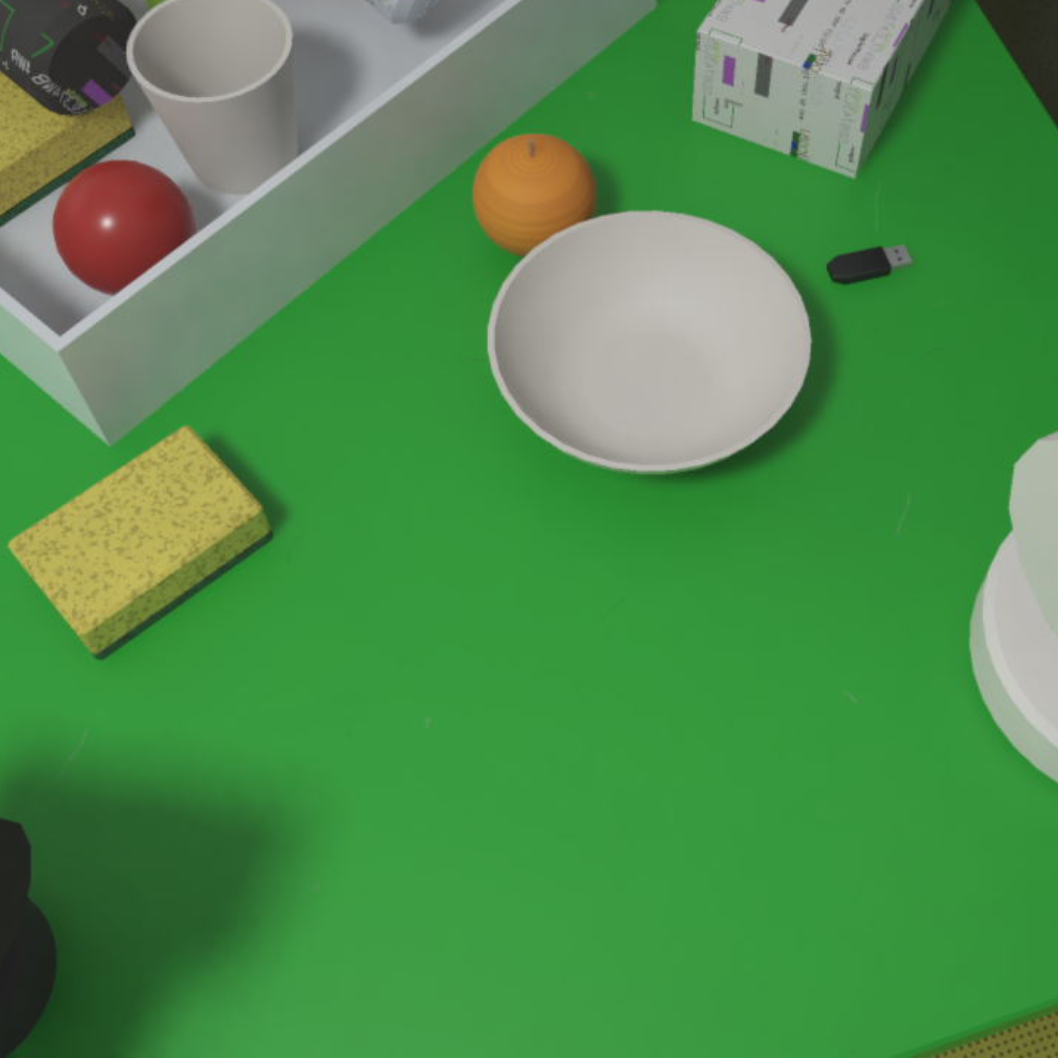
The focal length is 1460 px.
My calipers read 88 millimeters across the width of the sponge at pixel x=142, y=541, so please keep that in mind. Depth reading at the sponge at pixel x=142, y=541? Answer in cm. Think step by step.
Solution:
Actual size = 8.8 cm, as given
Endpoints: (102, 481), (187, 599)
Apparent size = √((187 − 102)² + (599 − 481)²) = 145 px
Distance from the camera = focal length × actual size / apparent size = 1460 × 8.8 / 145 = 88.6 cm
